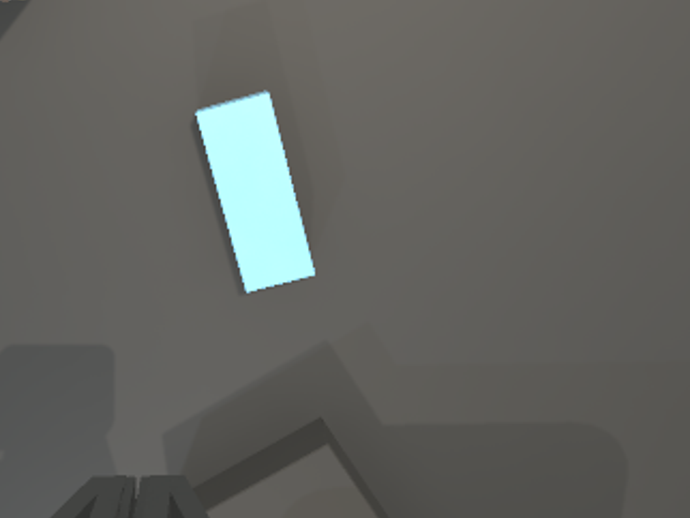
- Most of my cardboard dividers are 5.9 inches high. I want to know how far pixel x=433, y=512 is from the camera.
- Approx. 16.2 inches
